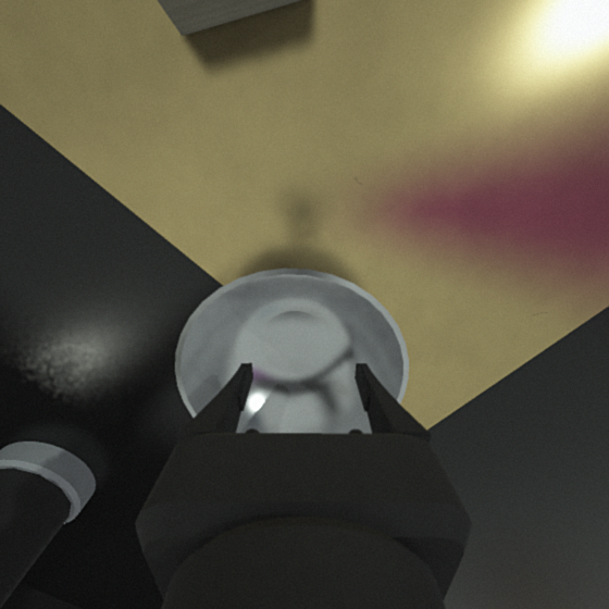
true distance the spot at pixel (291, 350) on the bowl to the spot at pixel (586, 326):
0.221 meters
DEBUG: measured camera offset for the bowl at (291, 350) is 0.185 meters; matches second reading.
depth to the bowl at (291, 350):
0.185 meters
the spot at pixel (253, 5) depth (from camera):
0.117 meters
